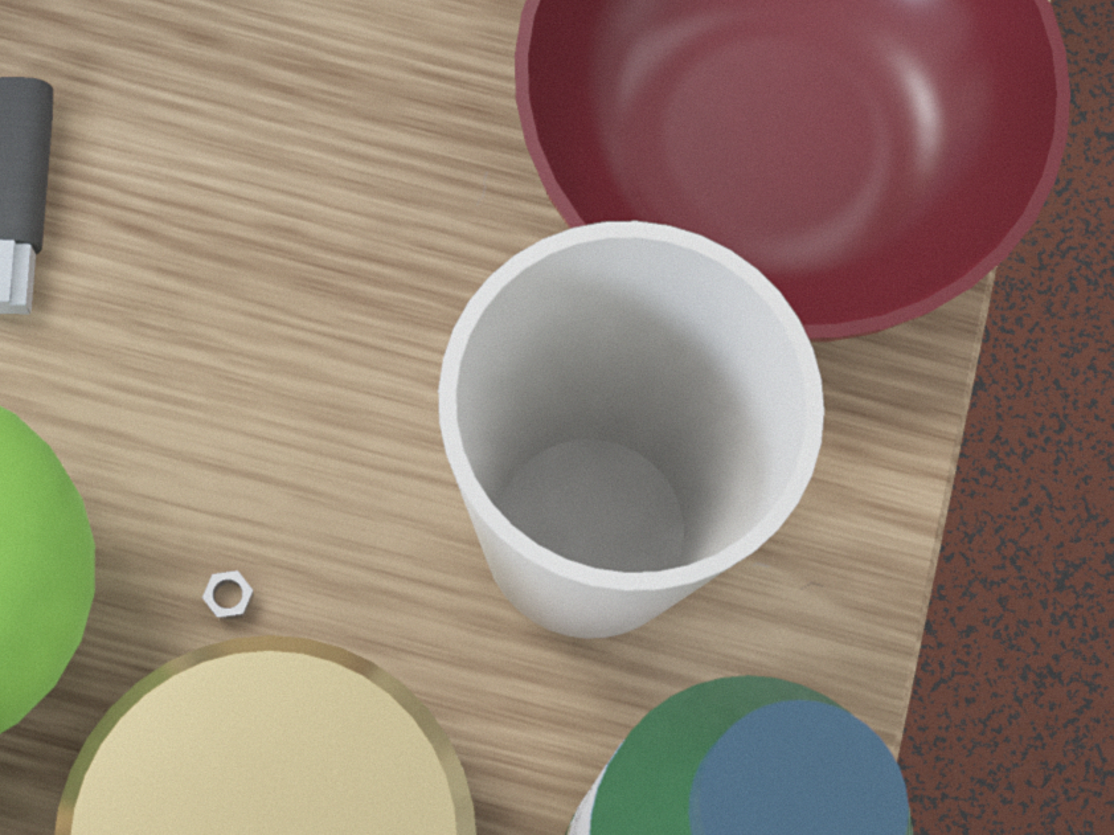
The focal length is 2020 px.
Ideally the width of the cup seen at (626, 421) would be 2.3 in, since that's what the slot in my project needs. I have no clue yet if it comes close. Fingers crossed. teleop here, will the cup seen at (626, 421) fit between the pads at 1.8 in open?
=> nope
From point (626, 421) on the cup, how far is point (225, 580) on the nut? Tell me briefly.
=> Looks like 3.8 in.
